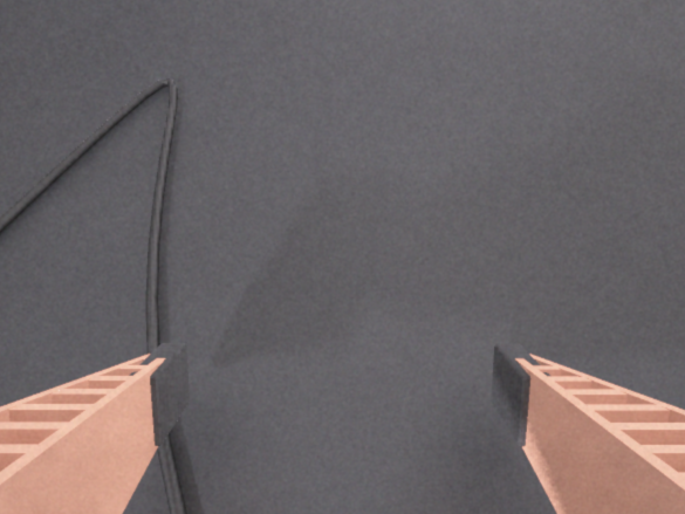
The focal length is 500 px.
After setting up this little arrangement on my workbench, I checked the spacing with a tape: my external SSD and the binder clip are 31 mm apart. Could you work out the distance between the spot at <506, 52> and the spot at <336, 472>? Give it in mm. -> 260 mm
